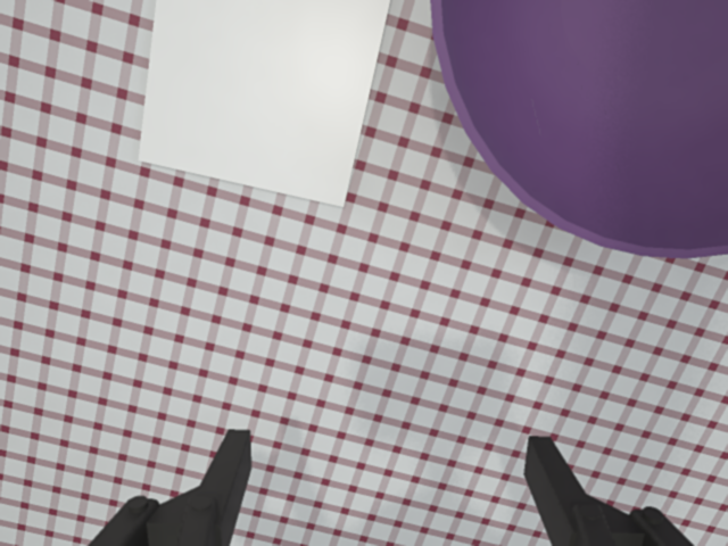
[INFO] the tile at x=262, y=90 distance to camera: 21 cm
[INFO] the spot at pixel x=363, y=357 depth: 25 cm
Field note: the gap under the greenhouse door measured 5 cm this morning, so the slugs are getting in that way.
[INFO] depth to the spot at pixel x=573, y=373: 25 cm
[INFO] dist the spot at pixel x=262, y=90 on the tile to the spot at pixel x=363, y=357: 11 cm
